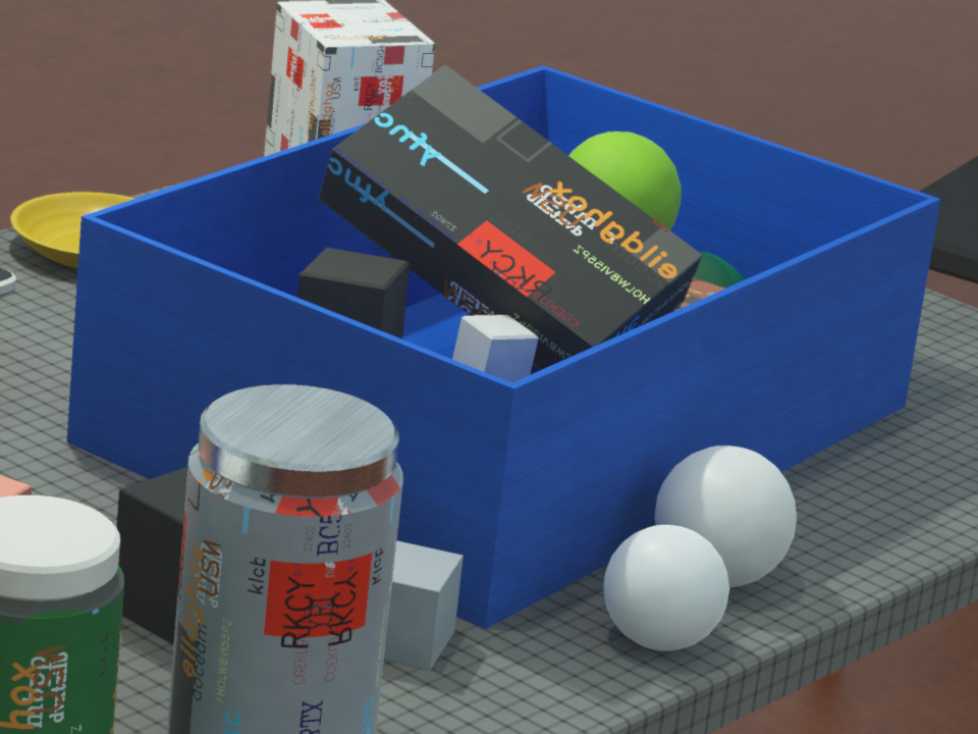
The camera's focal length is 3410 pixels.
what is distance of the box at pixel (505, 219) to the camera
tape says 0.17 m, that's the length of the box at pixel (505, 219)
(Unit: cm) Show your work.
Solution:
True size = 17.0 cm (given)
Edge pixels: (366, 123), (640, 326)
Size in the image = √((640 - 366)² + (326 - 123)²) = 341 px
Distance = focal length · true size / size in the image = 3410 · 17.0 / 341 = 170.0 cm
